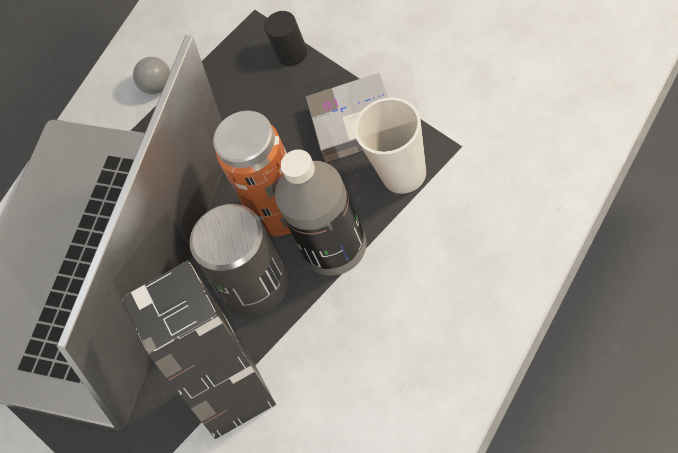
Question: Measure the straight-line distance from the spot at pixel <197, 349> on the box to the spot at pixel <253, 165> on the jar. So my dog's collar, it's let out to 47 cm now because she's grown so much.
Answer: Approx. 21 cm.

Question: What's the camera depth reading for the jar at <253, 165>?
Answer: Approx. 141 cm.

